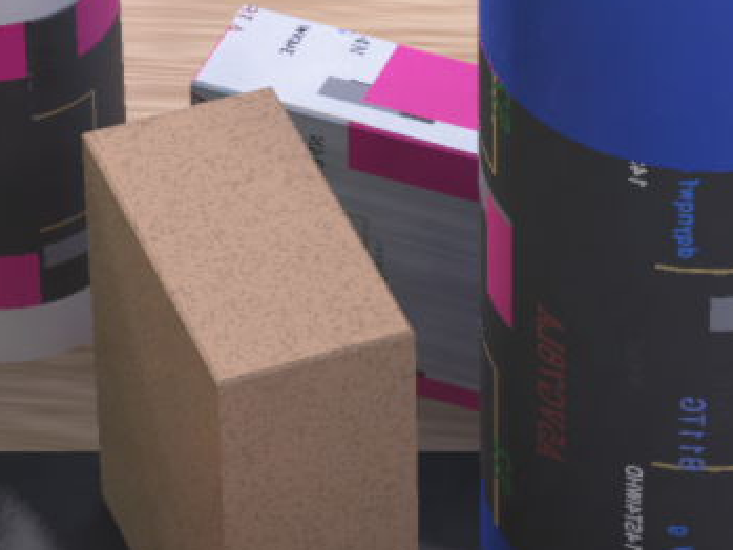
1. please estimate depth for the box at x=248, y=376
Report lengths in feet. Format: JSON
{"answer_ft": 4.3}
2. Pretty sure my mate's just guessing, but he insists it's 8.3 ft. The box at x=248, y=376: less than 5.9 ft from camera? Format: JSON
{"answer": true}
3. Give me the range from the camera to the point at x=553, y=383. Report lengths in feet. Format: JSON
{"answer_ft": 4.3}
